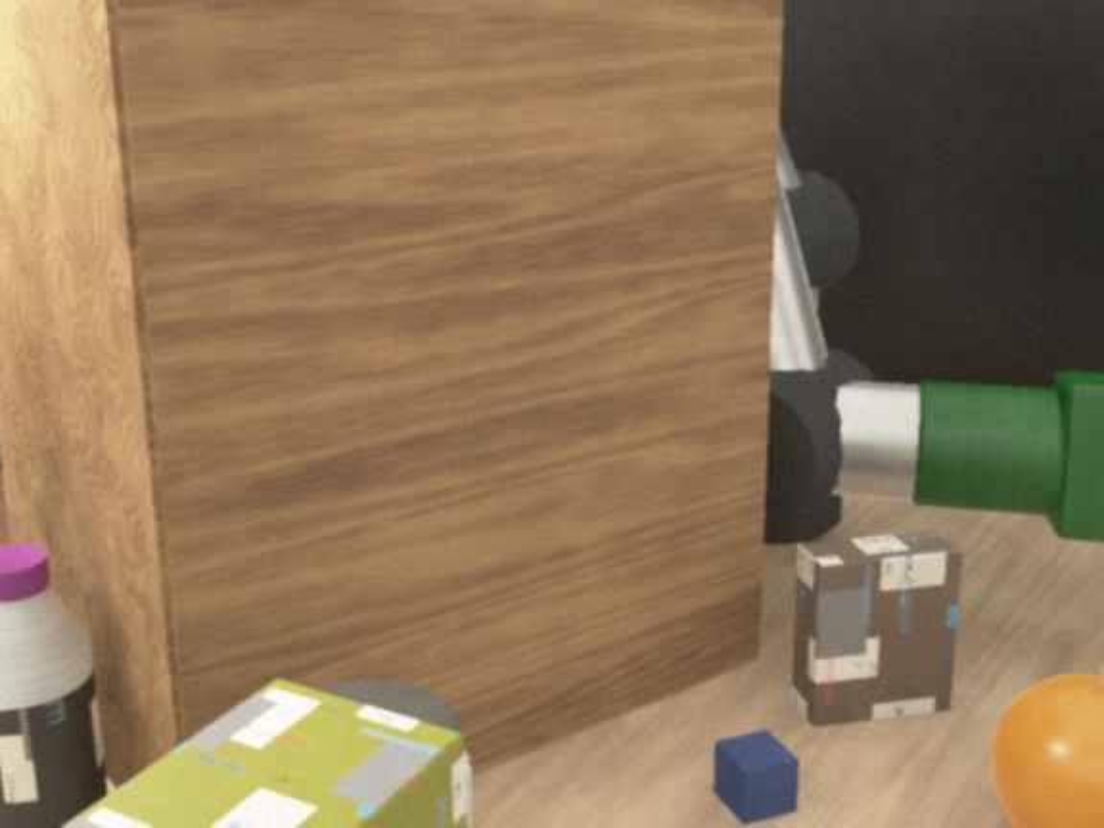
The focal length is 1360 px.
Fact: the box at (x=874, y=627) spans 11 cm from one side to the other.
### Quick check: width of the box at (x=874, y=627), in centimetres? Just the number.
11

